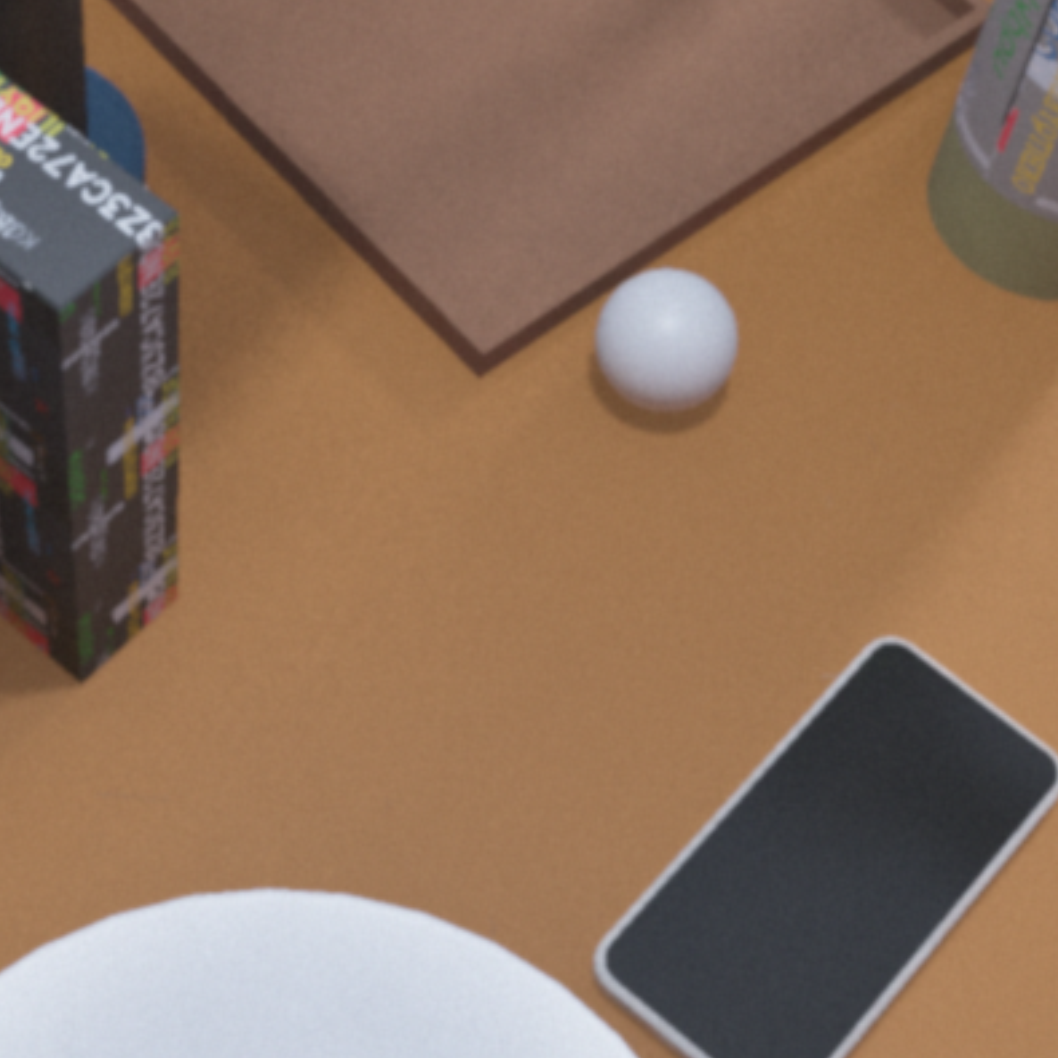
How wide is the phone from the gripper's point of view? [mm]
68

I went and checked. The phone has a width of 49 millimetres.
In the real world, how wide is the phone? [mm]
49

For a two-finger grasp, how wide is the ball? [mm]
30

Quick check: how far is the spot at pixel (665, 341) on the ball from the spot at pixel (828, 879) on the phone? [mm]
119

